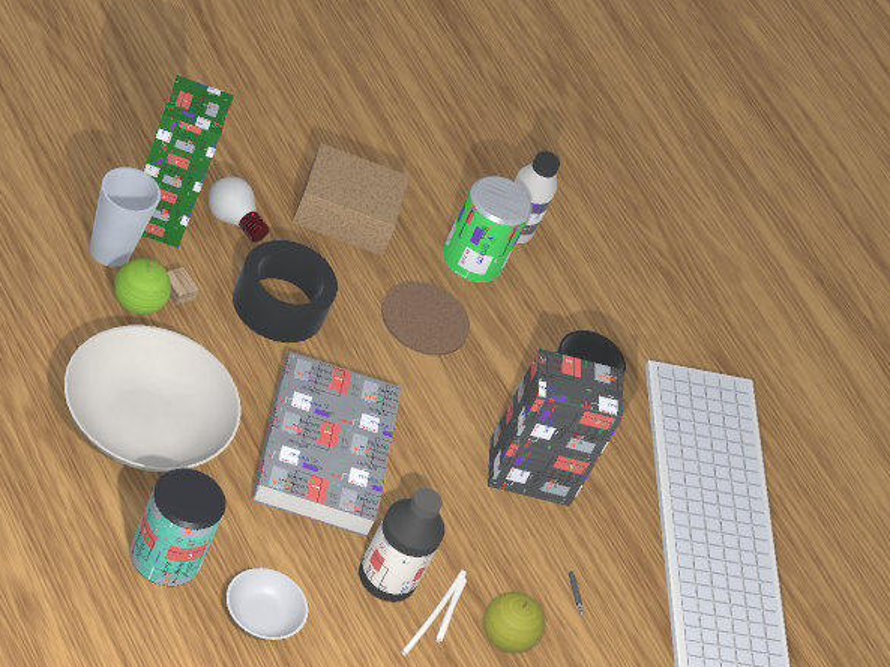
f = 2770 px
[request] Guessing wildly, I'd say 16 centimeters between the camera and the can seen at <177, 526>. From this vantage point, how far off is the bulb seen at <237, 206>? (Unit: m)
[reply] 3.12 m
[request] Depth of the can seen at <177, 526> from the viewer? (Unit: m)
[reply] 2.73 m
